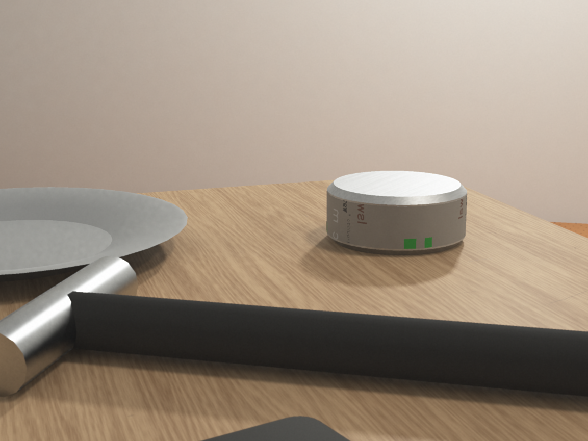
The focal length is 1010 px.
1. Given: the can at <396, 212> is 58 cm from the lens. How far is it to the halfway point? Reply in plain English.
It works out to 29 cm.
